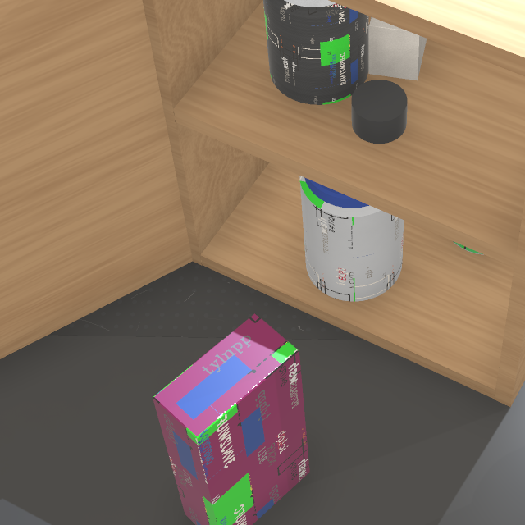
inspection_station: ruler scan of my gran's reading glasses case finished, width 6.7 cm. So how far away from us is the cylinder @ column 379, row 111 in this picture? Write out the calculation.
Physical span ≈ 3.9 cm
Opposite edges: (352, 111), (406, 111)
Span in pixels = 406 − 352 = 54 px
Focal length ≈ 1340 px
Depth = focal length × physical span ÷ span in pixels = 1340 × 3.9 ÷ 54 = 96.8 cm
